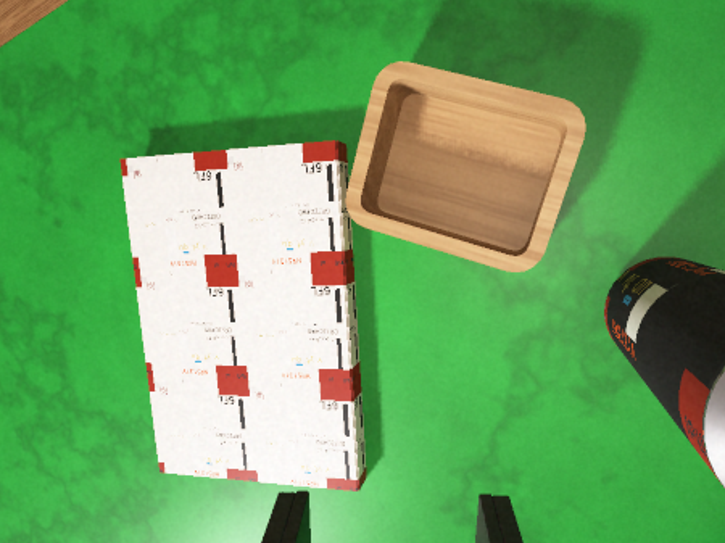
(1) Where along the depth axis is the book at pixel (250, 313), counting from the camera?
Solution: 27 centimeters.
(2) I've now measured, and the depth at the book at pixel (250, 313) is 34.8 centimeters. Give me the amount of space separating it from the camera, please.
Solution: 34.8 centimeters.
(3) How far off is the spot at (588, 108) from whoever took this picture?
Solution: 27.8 centimeters.
